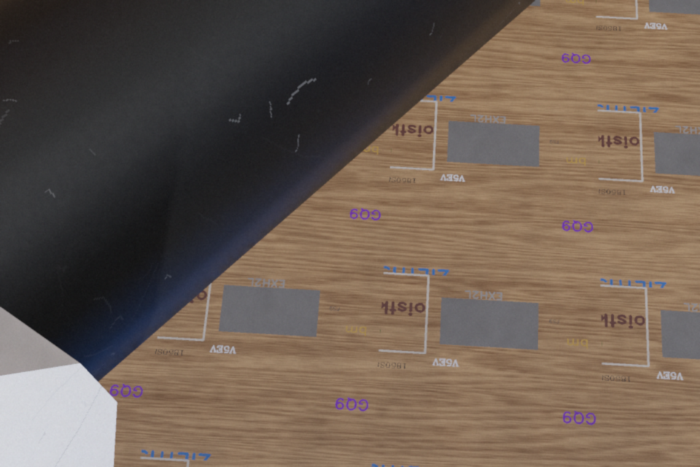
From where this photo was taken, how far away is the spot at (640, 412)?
1585 mm
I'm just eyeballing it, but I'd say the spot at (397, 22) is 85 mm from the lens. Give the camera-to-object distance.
393 mm
